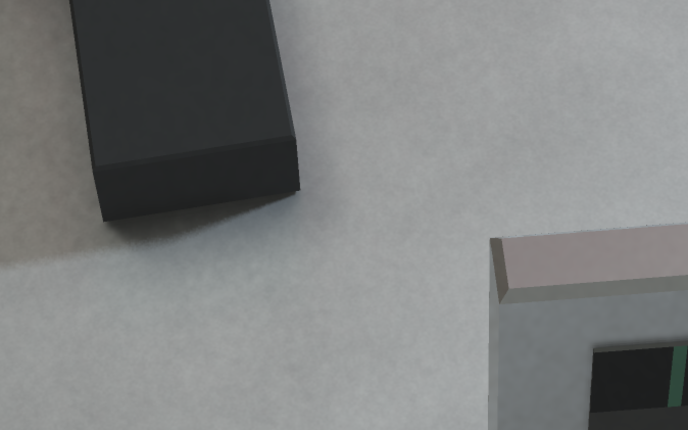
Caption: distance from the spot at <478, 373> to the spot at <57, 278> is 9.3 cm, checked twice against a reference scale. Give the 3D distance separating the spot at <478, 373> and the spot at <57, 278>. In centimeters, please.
From the spot at <478, 373> to the spot at <57, 278> it is 9.3 cm.

